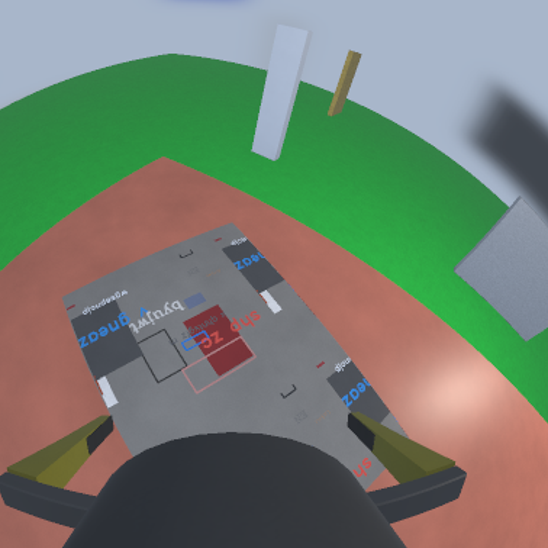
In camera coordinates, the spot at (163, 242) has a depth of 8.8 inches.
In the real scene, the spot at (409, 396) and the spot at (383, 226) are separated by 60.6 inches, point to point.
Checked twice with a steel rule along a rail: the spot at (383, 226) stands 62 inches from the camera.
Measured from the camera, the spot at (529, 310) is 51.6 inches away.
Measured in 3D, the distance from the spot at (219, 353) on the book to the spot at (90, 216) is 7.4 inches.
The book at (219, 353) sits 6.2 inches from the camera.
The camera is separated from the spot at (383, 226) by 62 inches.
